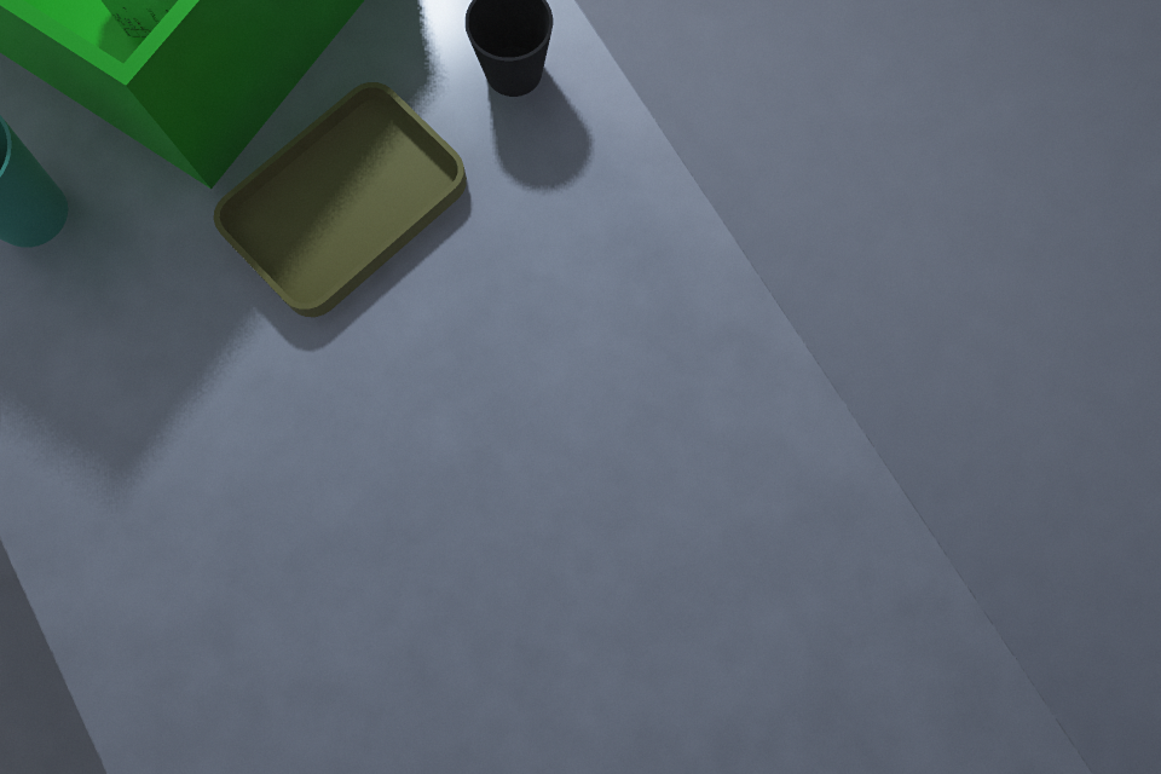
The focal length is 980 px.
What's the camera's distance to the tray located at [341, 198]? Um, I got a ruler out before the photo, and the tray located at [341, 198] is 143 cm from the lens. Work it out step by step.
Distance ≈ 143.0 cm, as given
Answer: 143.0 cm
